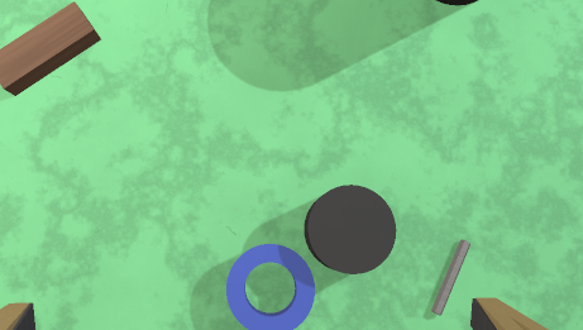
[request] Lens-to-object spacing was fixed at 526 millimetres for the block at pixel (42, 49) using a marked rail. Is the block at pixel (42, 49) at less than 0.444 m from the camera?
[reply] No
